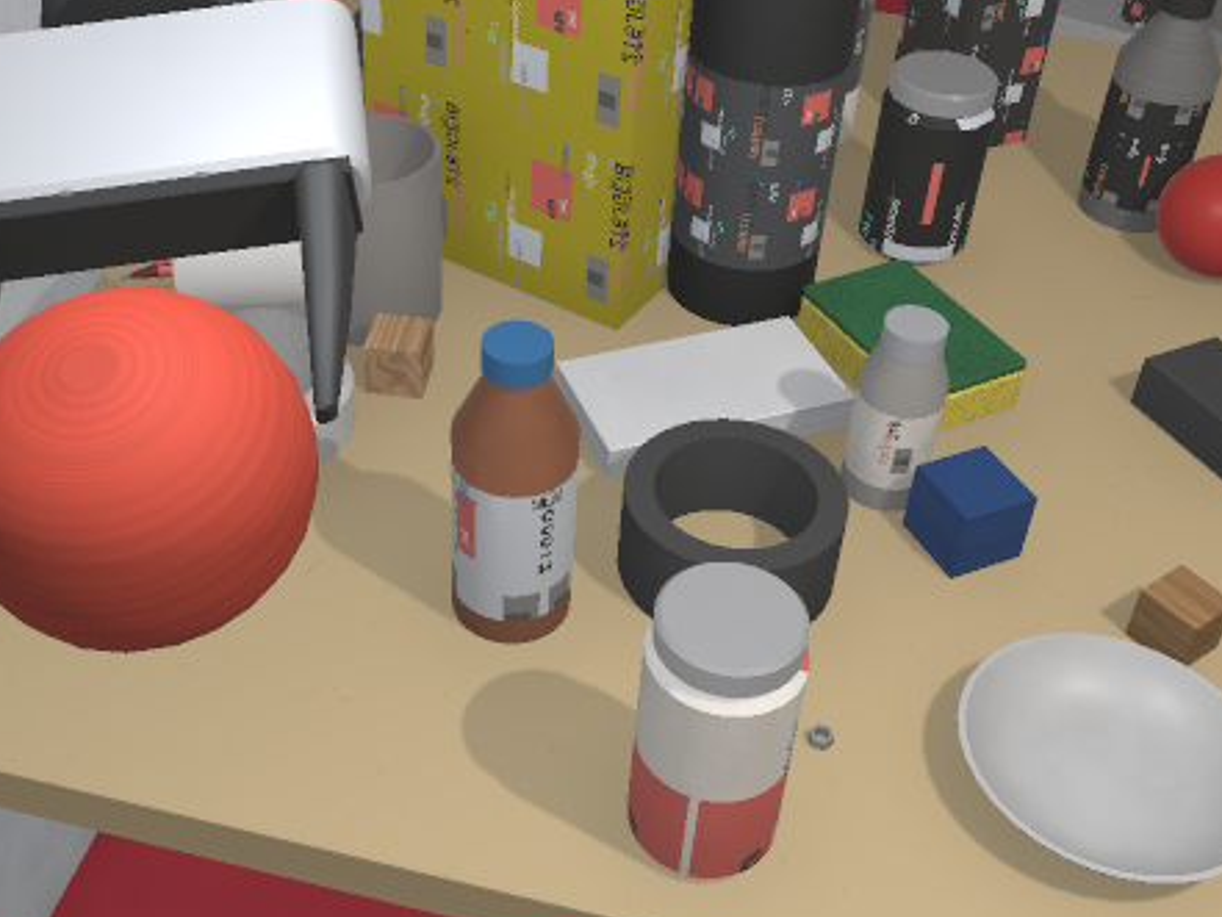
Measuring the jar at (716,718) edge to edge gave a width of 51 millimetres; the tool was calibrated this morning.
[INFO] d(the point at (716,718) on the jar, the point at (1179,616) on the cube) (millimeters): 238
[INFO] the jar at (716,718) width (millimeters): 51
